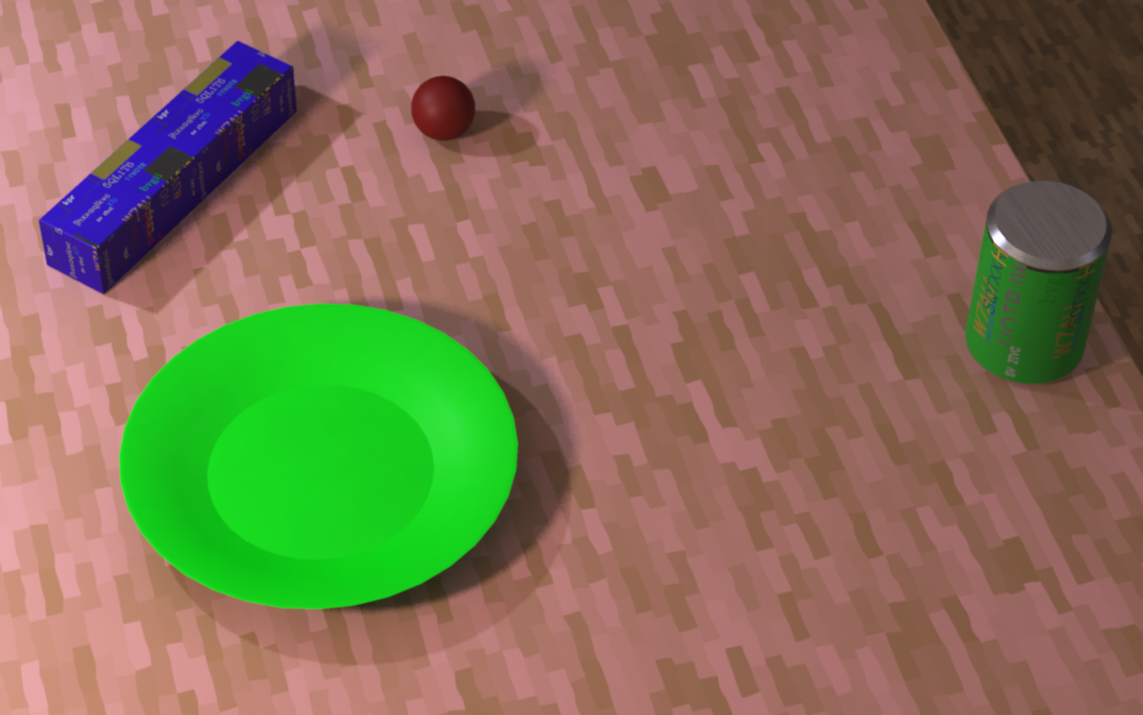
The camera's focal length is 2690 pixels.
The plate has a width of 0.23m.
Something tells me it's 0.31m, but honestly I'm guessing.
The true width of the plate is 0.23m.
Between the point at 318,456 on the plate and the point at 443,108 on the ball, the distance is 0.28m.
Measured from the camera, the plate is 1.6m away.
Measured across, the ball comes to 0.04m.
